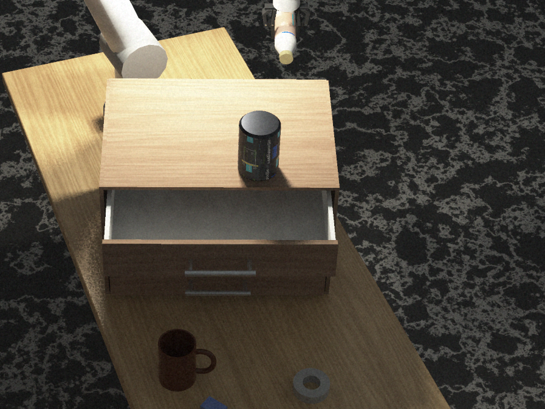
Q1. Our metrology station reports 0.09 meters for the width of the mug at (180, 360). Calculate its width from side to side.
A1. 0.09 meters

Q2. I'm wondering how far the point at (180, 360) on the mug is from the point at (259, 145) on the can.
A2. Straight line: 0.38 meters.

